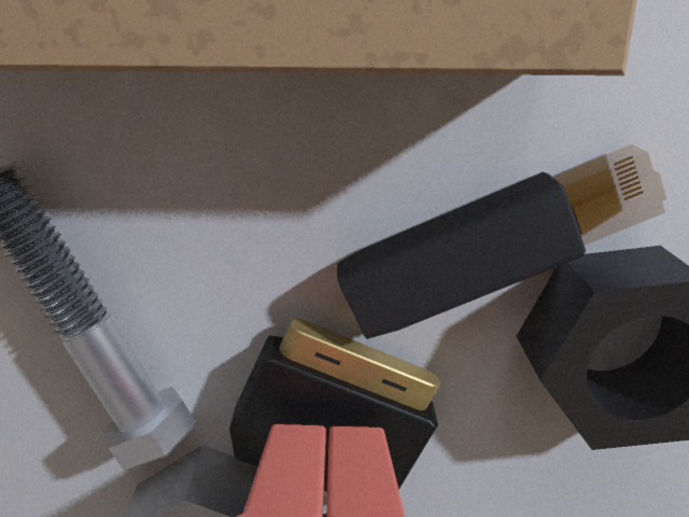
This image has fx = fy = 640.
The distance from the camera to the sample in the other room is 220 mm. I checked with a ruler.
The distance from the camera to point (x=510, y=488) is 141 mm.
